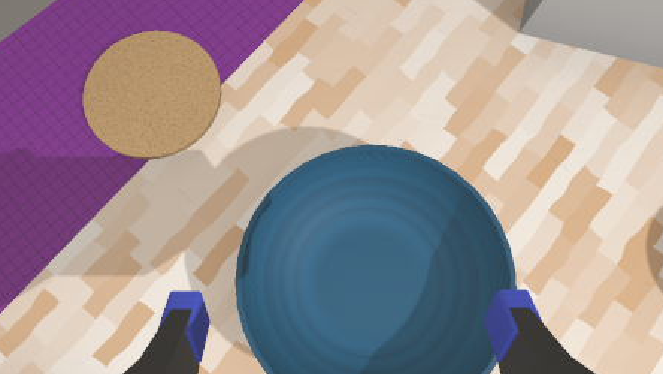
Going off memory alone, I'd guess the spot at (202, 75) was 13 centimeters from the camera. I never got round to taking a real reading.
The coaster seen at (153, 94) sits 28.5 centimeters from the camera.
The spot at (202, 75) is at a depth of 28.9 centimeters.
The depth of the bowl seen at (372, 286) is 25.3 centimeters.
